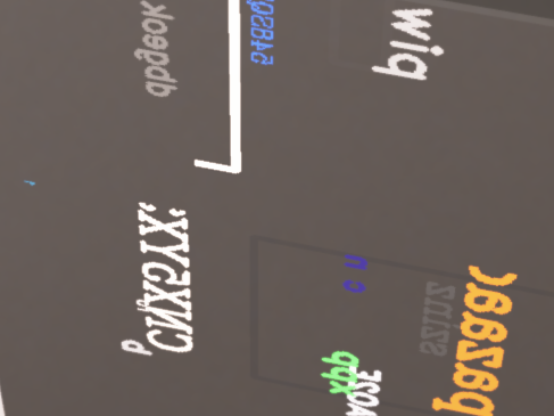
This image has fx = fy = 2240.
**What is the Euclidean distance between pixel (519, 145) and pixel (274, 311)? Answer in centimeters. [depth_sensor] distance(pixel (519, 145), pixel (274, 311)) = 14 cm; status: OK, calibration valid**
14 cm

